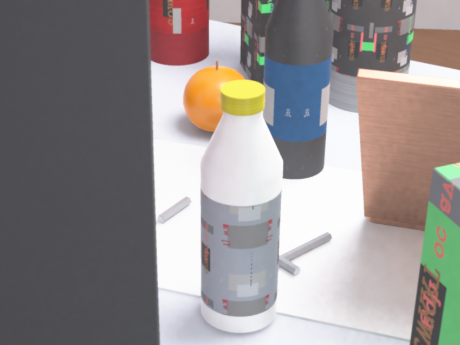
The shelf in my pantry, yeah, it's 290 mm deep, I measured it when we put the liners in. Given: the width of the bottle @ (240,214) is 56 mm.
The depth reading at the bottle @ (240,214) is 698 mm.
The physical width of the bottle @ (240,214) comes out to 56 mm.
